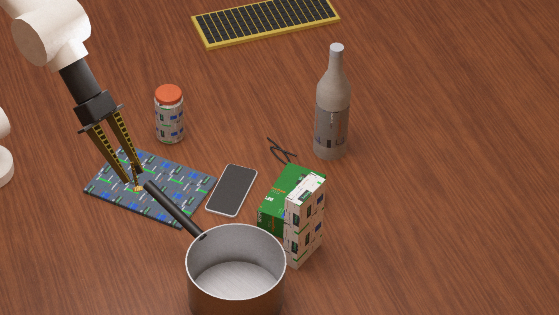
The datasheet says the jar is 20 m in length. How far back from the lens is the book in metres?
2.81 m
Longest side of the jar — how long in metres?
Roughly 0.14 m. The 20 m figure must have the wrong number or unit.
